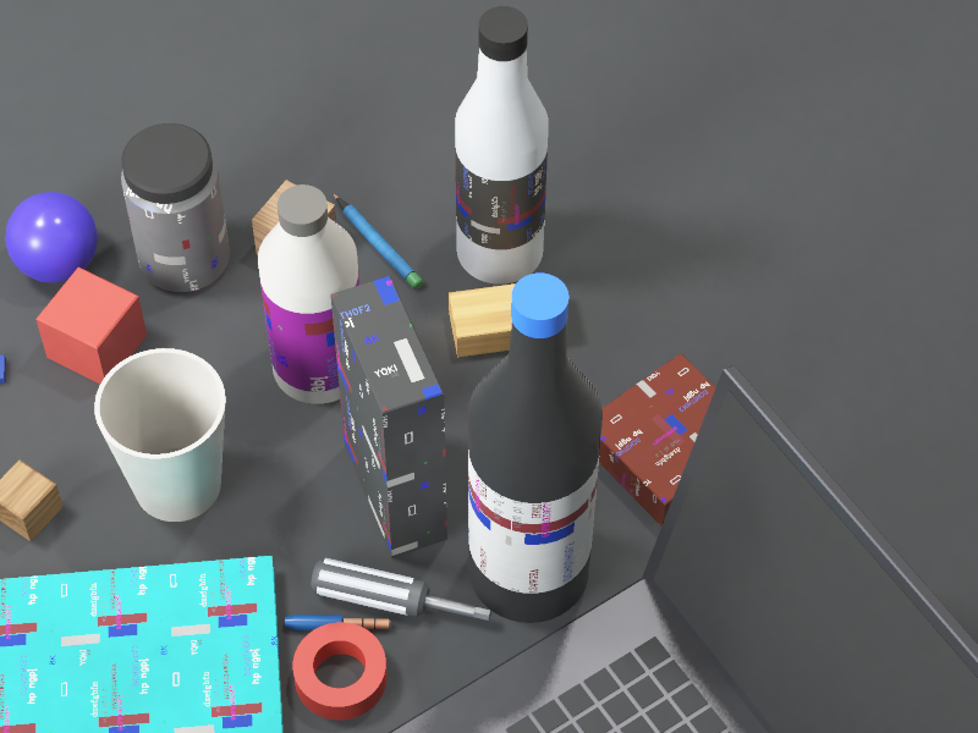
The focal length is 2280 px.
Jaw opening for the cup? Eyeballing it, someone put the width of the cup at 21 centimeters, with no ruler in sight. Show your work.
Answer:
Distance ~ 139.4 cm
Edge pixels: (103, 434), (223, 434)
Size in the image = 223 - 103 = 120 px
True size = distance * size in the image / focal length = 139.4 * 120 / 2280 = 7.3 cm
